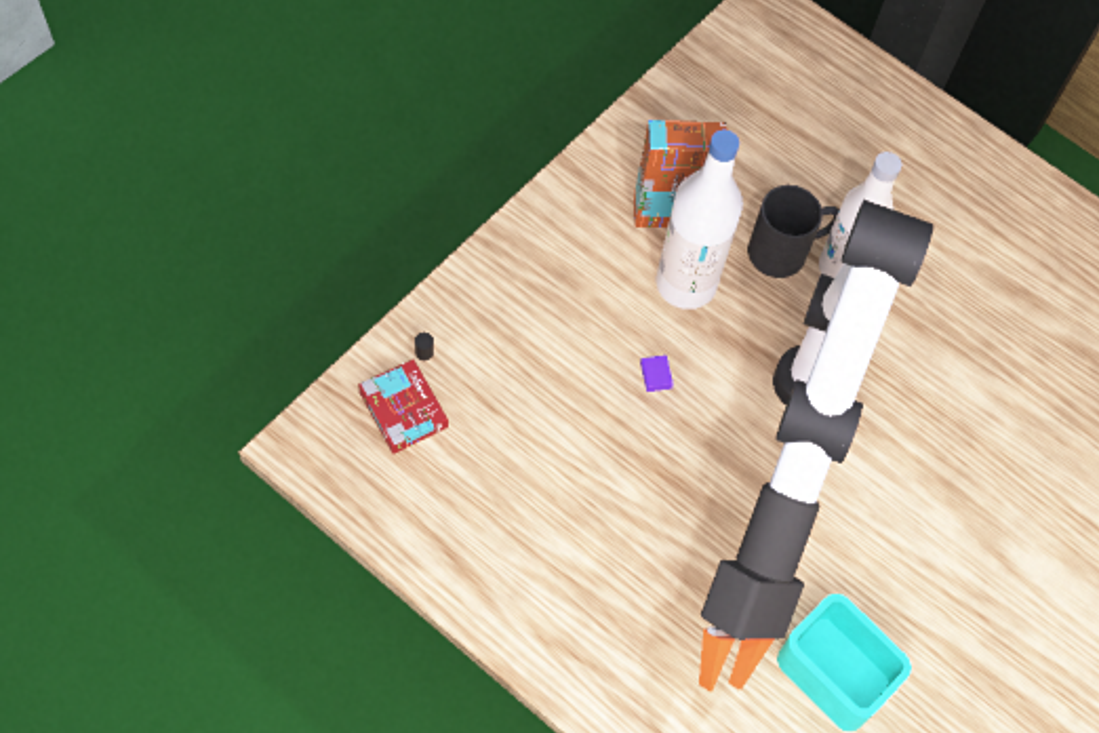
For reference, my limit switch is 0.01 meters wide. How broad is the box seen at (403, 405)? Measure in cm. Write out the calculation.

Depth ~ 166.2 cm
Endpoints: (375, 419), (430, 392)
Apparent size = sqrt((430 - 375)**2 + (419 - 392)**2) = 61 px
Focal length ~ 1480 px
Real size = depth * apparent size / focal length = 166.2 * 61 / 1480 = 6.9 cm
